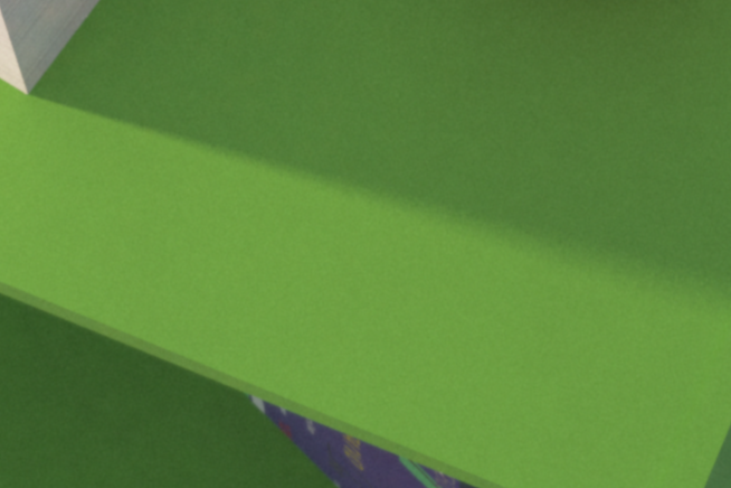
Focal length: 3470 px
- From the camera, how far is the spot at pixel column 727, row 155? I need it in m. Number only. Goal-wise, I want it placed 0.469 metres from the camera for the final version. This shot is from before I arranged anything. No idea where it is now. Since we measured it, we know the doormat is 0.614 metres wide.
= 0.648
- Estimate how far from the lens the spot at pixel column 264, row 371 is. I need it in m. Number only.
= 0.637
